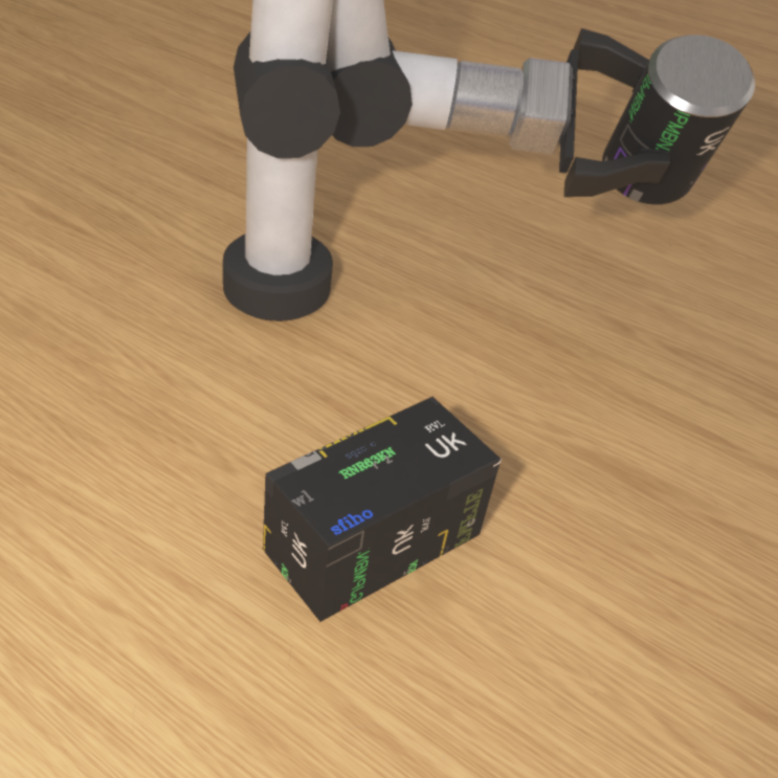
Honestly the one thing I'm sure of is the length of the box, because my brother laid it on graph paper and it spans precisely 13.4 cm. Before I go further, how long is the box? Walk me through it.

Actual size ≈ 13.4 cm, as given
No estimate is needed, so the answer is 13.4 cm.
